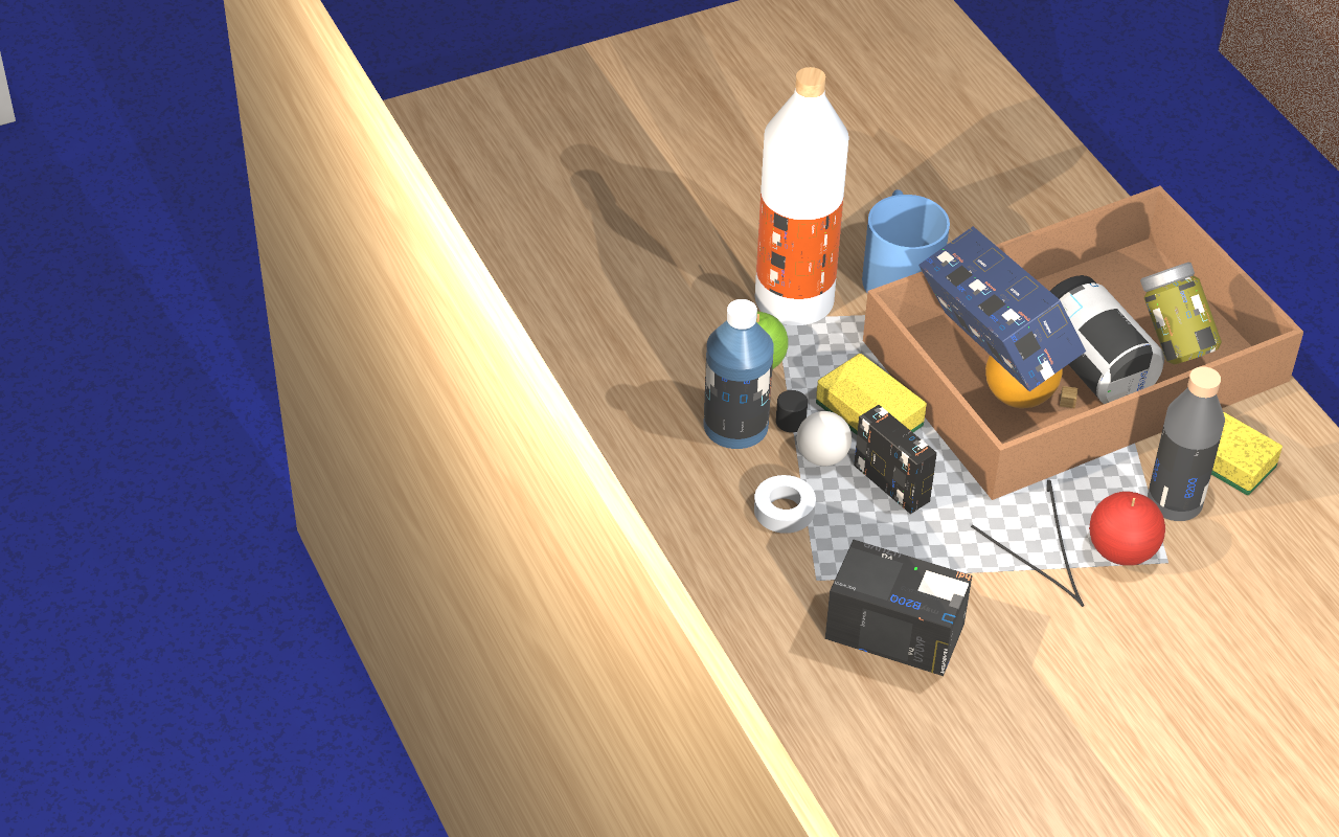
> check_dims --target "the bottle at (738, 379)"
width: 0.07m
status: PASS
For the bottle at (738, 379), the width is 0.07m.
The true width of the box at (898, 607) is 0.14m.
